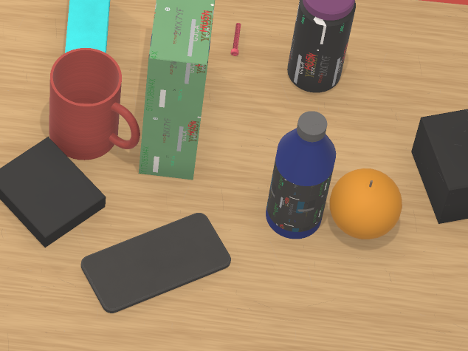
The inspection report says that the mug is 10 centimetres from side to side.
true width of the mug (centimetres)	10
